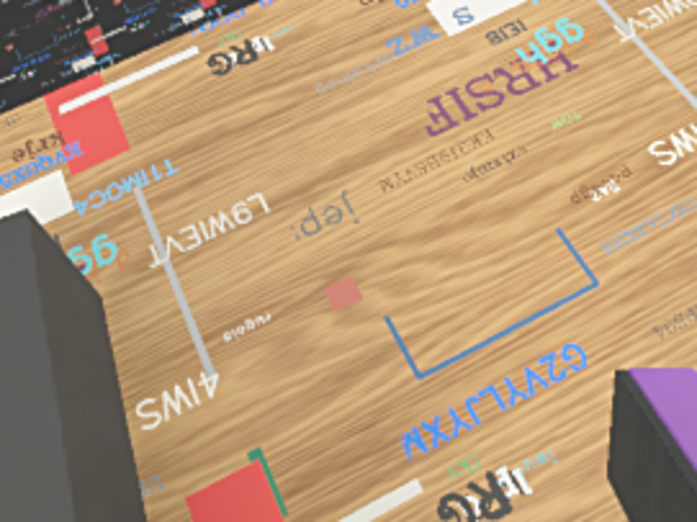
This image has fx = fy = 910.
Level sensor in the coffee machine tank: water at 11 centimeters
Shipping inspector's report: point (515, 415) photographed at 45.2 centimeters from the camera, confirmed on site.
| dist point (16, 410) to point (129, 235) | 16.6 centimeters. |
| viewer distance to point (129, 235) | 52.8 centimeters. |
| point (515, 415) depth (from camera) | 45.2 centimeters. |
